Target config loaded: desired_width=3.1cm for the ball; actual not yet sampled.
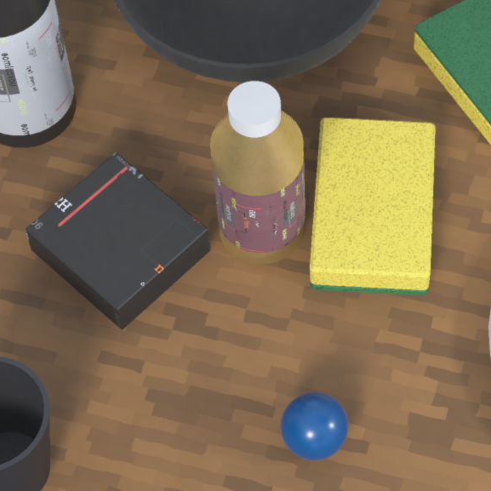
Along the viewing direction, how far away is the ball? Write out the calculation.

True span ≈ 3.8 cm
Edge pixels: (281, 426), (347, 426)
Span in pixels = 347 - 281 = 66 px
Focal length ≈ 1740 px
Distance from the camera = focal length · true span / span in pixels = 1740 · 3.8 / 66 = 100.2 cm
